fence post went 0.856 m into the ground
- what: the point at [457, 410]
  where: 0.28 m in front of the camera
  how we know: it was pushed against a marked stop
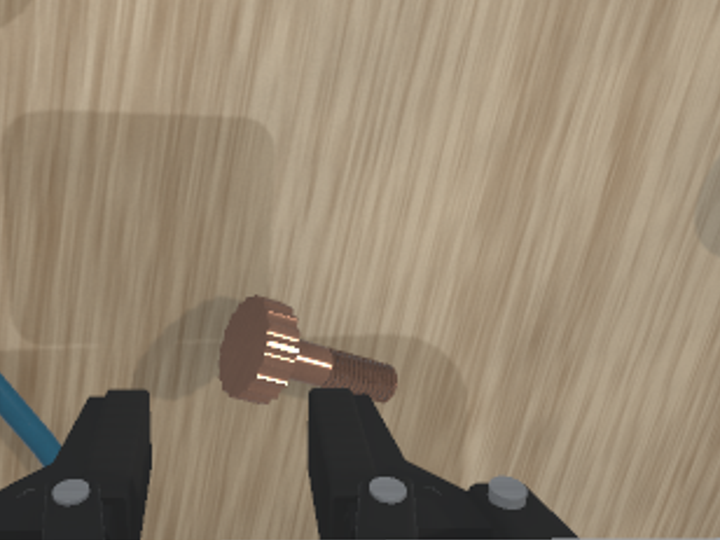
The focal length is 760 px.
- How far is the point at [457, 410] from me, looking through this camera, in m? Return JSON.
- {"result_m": 0.28}
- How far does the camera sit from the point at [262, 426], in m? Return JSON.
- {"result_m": 0.247}
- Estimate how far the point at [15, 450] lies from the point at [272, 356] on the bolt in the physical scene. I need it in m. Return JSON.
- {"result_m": 0.082}
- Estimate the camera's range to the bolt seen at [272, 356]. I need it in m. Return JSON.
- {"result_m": 0.204}
